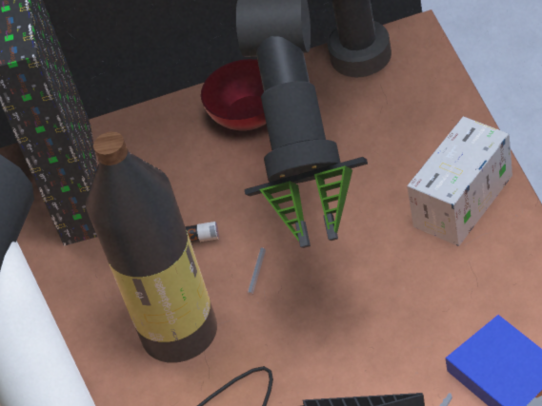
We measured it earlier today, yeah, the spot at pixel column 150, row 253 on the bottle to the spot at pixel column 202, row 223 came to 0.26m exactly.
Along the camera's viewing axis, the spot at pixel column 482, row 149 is 1.75m out.
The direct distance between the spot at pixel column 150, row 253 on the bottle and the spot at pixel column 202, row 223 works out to 0.26m.
